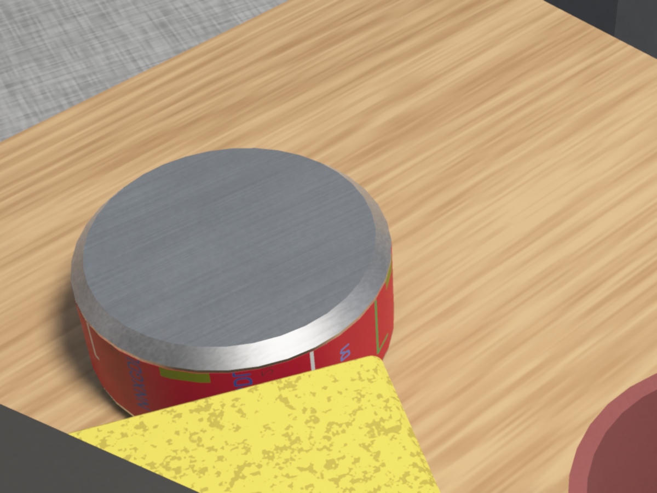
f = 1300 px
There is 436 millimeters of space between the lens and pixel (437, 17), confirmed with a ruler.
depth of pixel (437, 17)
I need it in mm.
The range from the camera to pixel (437, 17) is 436 millimeters.

